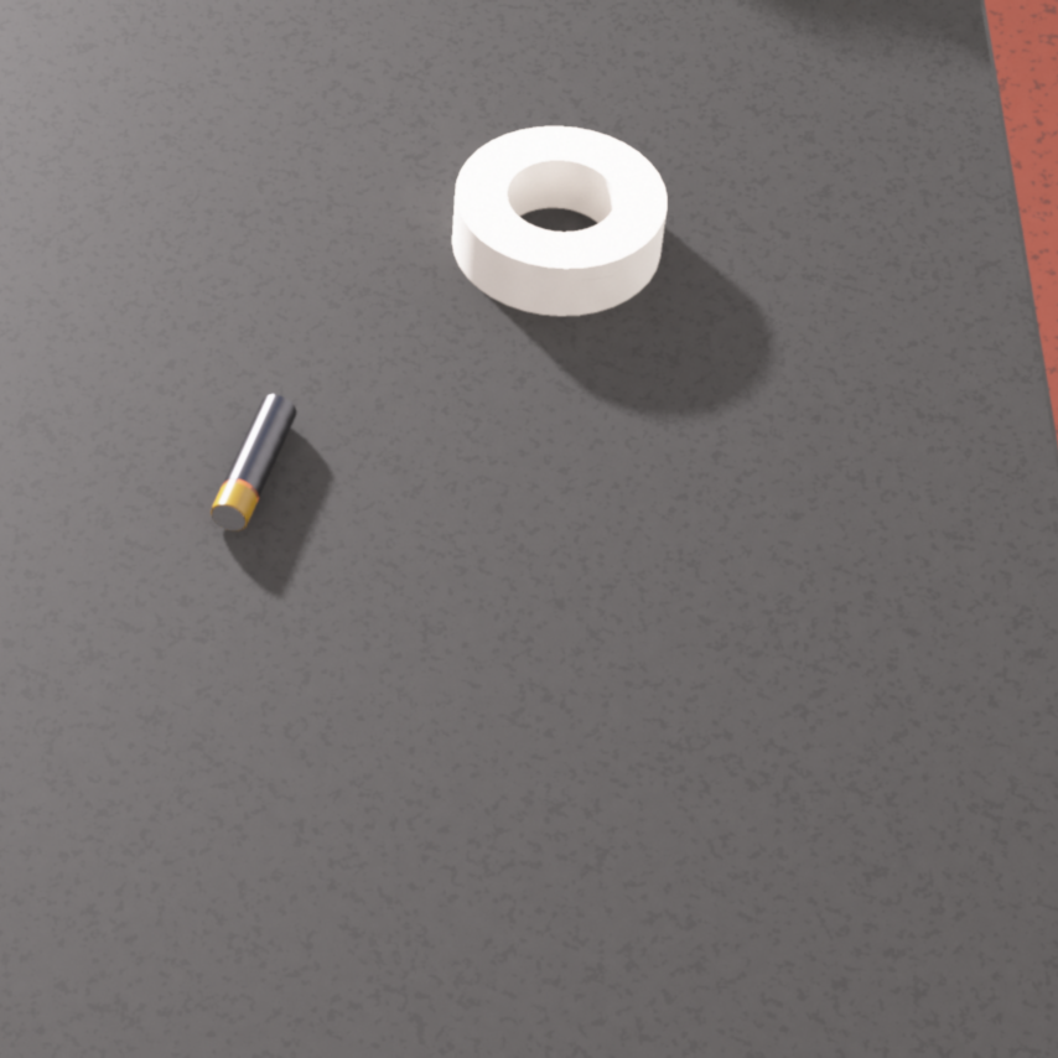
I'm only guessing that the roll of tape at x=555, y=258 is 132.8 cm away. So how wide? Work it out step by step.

Depth ≈ 86.1 cm
Opposite edges: (455, 212), (662, 229)
Apparent size = √((662 - 455)² + (229 - 212)²) = 208 px
Focal length ≈ 2960 px
Physical size = depth · apparent size / focal length = 86.1 · 208 / 2960 = 6.1 cm
